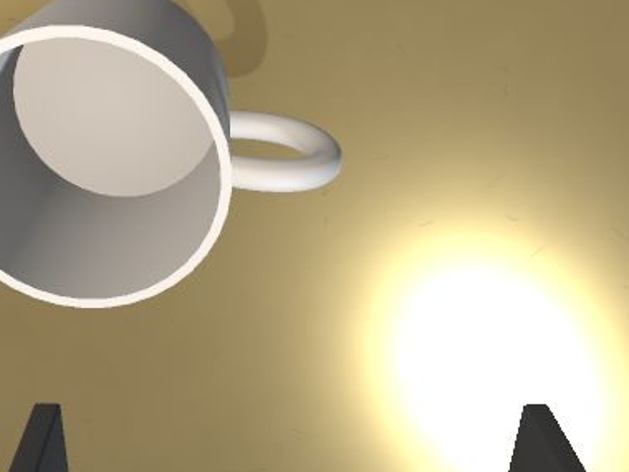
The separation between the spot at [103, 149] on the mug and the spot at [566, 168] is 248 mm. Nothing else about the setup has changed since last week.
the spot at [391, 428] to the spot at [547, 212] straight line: 168 mm
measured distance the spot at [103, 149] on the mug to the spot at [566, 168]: 248 mm
